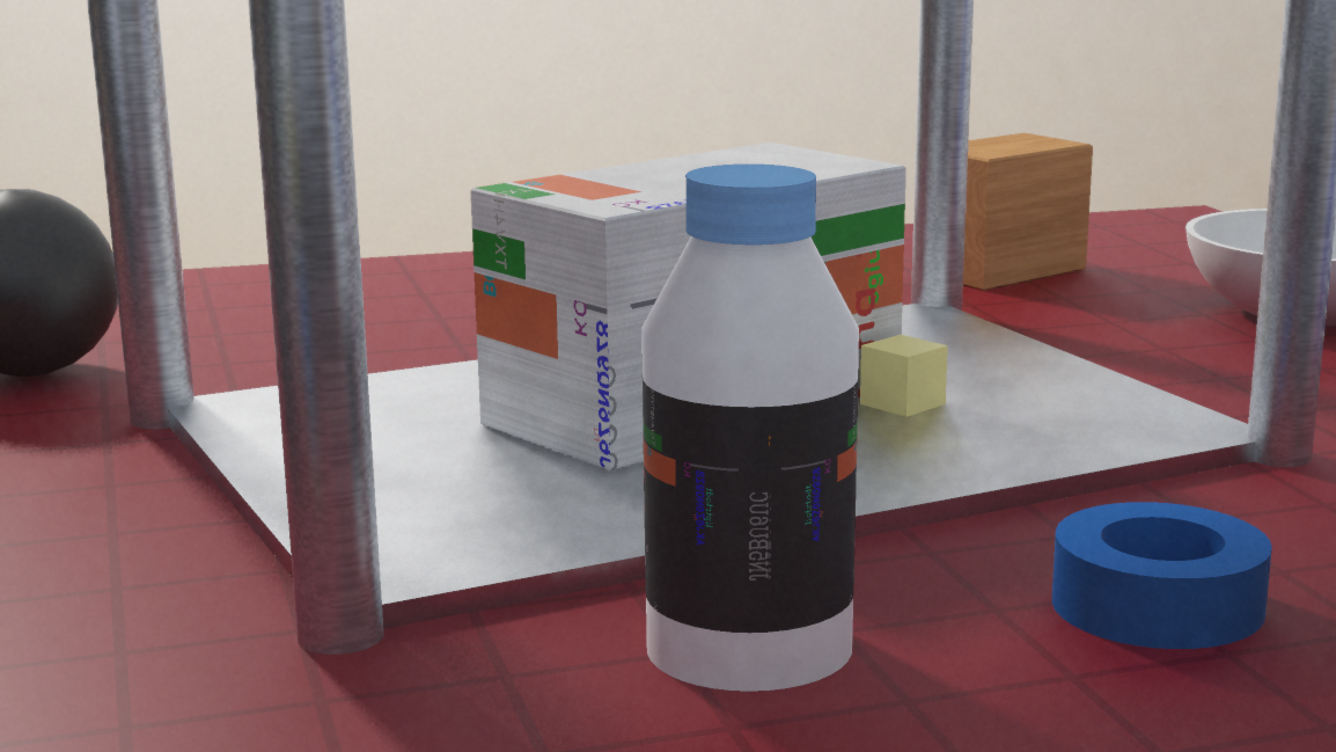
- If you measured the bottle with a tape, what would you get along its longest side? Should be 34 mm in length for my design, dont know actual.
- About 123 mm.
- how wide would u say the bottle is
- About 50 mm.
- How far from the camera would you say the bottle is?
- About 441 mm.
